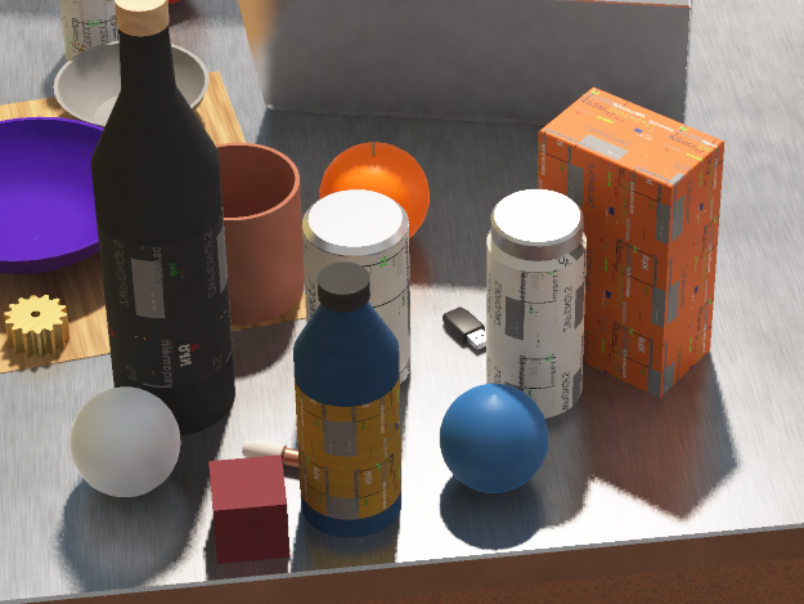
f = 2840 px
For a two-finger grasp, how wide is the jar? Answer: 0.06 meters
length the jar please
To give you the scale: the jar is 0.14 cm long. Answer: 0.14 cm can't be right. It looks like about 0.14 meters.
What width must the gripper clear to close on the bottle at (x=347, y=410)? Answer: 0.06 meters
